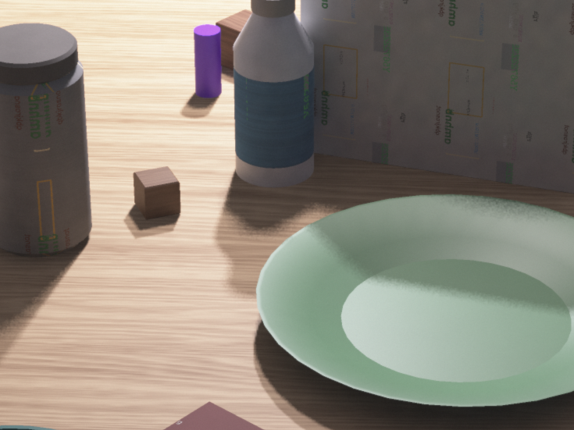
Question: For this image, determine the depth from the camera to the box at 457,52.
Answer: 1.49 metres.

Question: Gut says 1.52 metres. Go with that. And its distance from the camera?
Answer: 1.49 metres.

